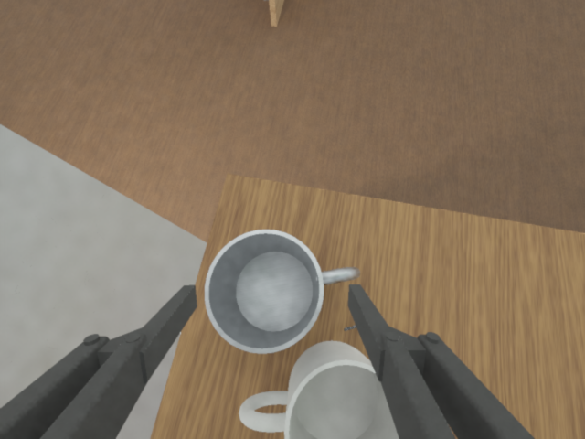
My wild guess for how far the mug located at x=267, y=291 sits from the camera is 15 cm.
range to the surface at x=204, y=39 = 152.3 cm
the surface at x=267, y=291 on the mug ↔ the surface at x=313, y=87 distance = 140.7 cm
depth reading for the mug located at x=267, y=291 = 26.3 cm
